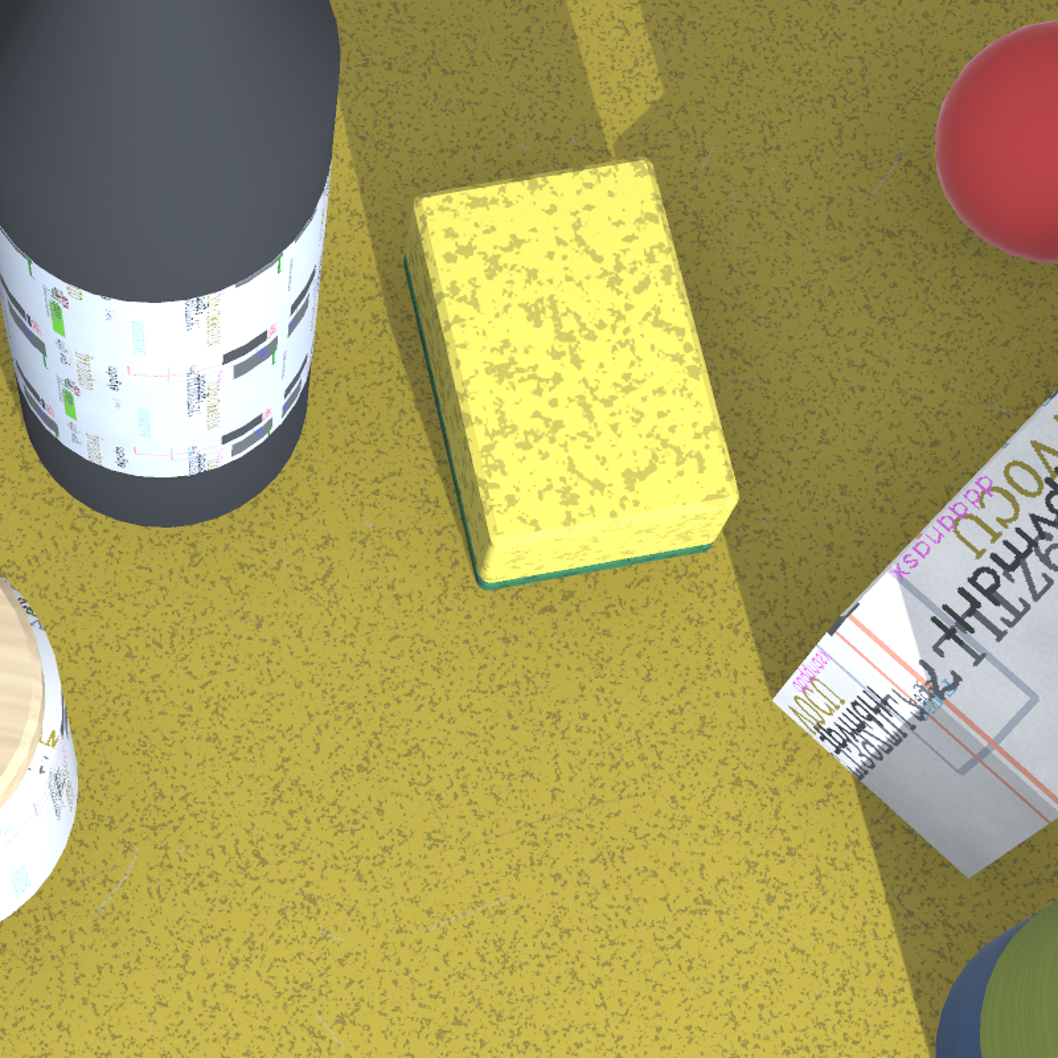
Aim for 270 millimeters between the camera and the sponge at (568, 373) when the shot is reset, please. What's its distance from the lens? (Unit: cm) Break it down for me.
Actual size ≈ 10.3 cm
Opposite edges: (525, 176), (614, 568)
Size in the image = sqrt((614 - 525)^2 + (568 - 176)^2) = 402 px
Focal length ≈ 2670 px
Distance = focal length * actual size / size in the image = 2670 * 10.3 / 402 = 68.4 cm
